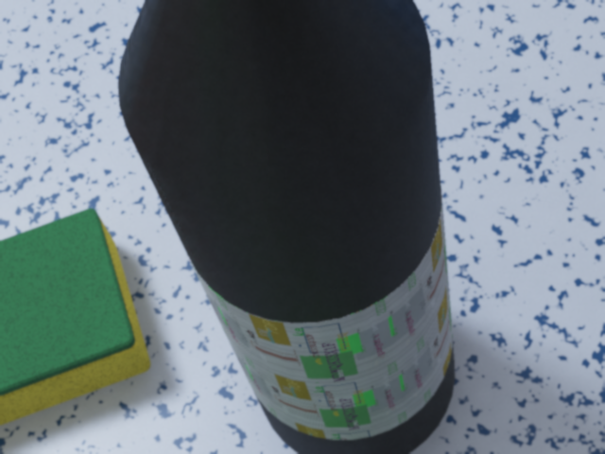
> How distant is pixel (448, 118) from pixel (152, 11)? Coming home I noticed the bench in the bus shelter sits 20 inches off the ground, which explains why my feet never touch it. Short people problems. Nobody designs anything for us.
About 12.1 inches
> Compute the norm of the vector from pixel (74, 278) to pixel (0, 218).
About 3.3 inches
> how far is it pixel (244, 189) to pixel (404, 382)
About 6.3 inches
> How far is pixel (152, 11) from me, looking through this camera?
About 12.2 inches
